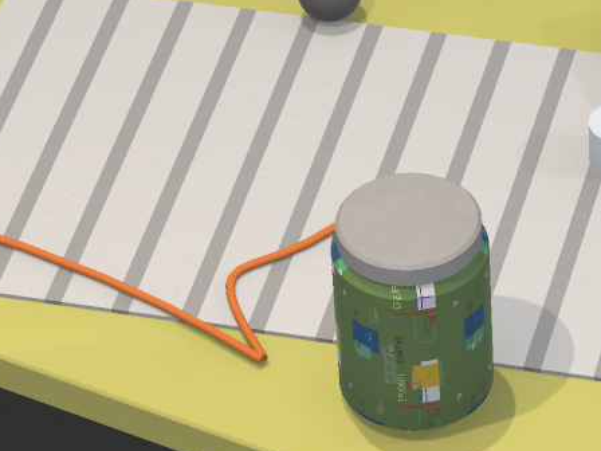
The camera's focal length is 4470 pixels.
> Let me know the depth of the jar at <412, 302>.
The jar at <412, 302> sits about 2.36 m away.
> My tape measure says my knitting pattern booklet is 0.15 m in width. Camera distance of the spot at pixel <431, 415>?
2.42 m, roughly.
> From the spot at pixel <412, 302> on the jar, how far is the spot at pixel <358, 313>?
About 0.03 m, straight-line.
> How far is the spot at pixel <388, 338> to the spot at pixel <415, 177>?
Looks like 0.09 m.
